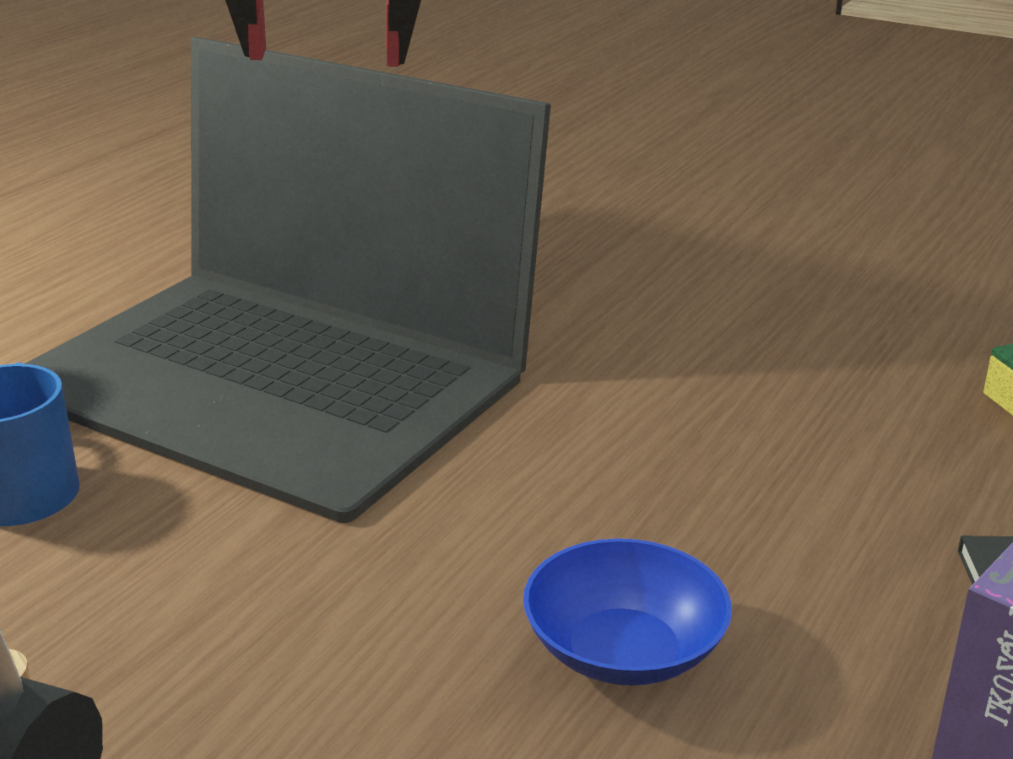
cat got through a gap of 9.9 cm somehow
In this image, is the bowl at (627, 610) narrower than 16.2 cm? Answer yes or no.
yes

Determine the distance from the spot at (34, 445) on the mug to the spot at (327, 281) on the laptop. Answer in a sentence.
That's roughly 31.6 cm.

